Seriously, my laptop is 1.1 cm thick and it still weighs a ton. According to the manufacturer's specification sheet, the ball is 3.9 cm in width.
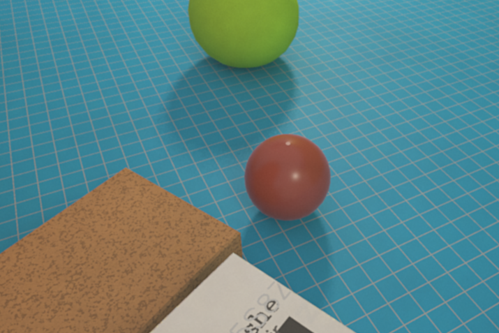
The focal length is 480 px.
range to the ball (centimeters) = 20.7
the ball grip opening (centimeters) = 3.9
